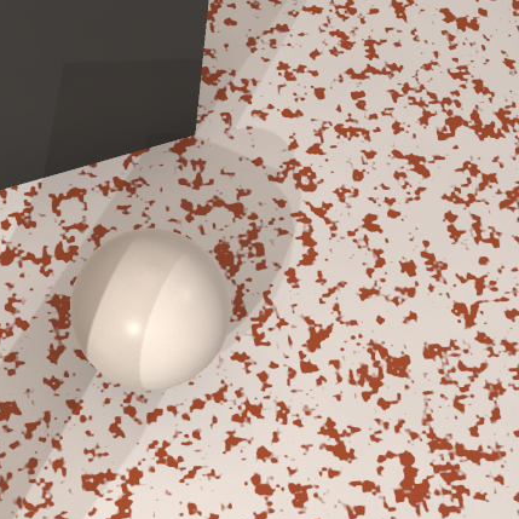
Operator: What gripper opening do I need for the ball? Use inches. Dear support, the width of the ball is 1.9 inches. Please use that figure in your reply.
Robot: 1.9
